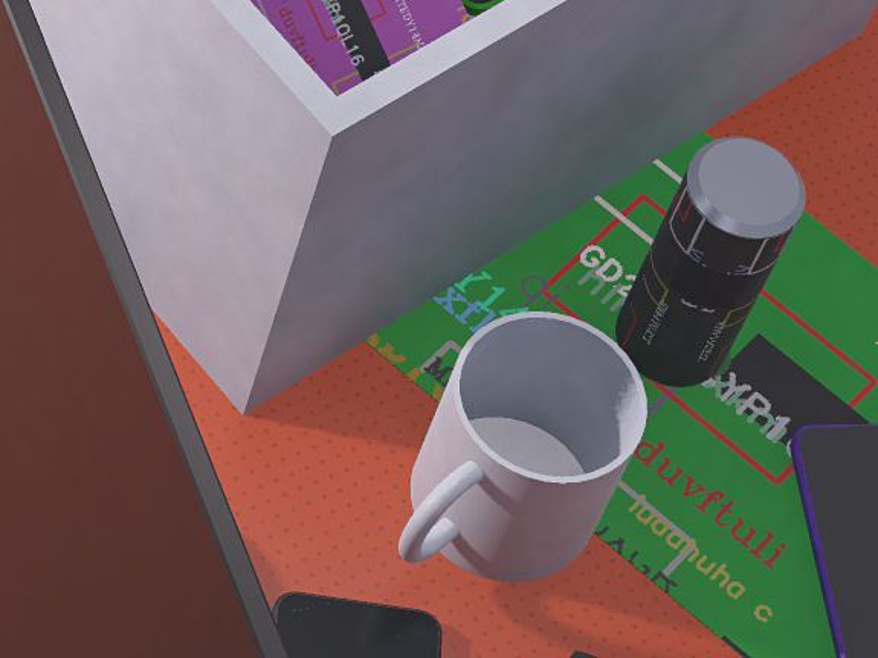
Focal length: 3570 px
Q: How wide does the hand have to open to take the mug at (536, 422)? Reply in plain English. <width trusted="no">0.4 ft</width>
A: The span of the mug at (536, 422) from edge to edge is 0.3 ft.
